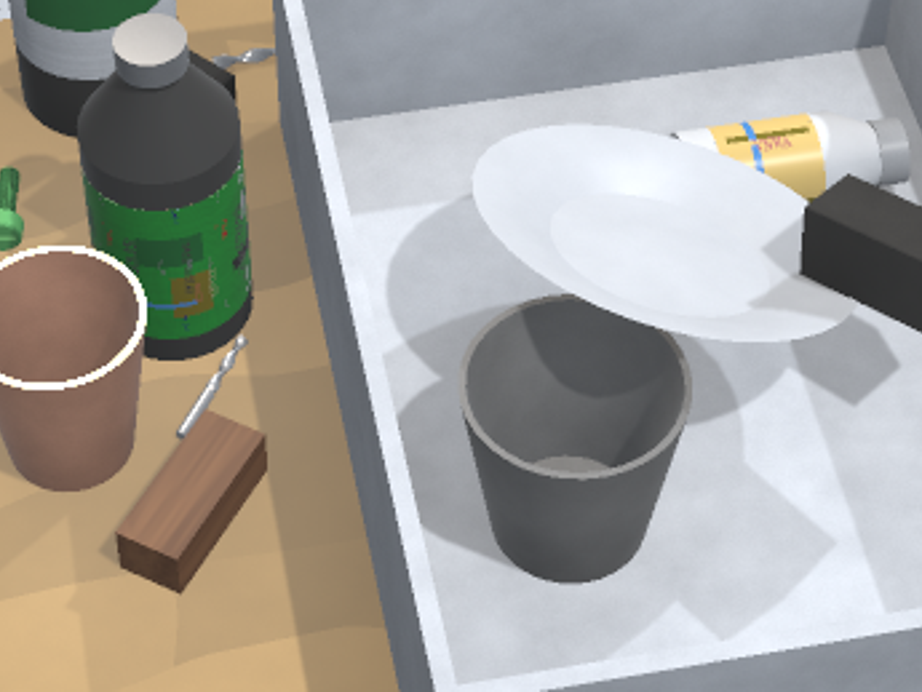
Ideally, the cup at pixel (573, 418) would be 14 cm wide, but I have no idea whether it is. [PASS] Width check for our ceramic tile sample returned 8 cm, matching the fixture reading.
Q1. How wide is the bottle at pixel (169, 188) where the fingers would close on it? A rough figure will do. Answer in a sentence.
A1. The bottle at pixel (169, 188) has a width of 6 cm.

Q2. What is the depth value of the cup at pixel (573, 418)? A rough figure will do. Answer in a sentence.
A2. The cup at pixel (573, 418) has a depth from the camera of 120 cm.

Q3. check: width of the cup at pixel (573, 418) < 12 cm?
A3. Yes.

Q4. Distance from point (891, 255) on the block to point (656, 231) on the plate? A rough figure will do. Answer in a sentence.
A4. The 3D distance between point (656, 231) on the plate and point (891, 255) on the block comes to 11 cm.

